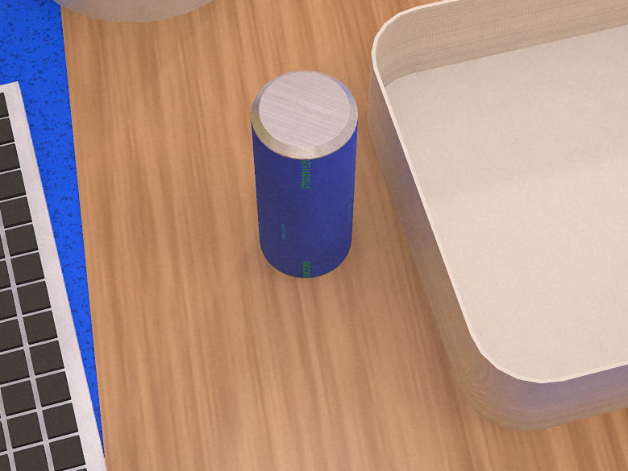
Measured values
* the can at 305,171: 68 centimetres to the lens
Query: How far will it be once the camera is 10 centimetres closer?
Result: 58 centimetres
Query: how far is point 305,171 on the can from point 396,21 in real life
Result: 16 centimetres
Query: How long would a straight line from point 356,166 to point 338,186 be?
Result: 12 centimetres
